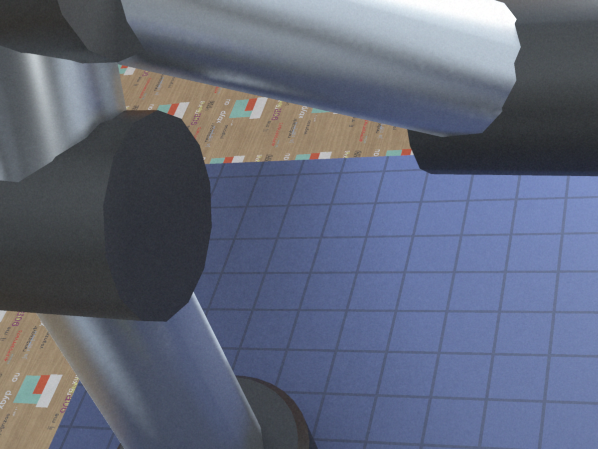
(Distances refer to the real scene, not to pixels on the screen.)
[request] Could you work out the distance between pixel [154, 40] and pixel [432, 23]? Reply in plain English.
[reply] Straight line: 97mm.
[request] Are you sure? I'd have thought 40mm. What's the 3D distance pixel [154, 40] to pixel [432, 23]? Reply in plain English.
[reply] Close to 97mm.
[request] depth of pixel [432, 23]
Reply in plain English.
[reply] About 382mm.
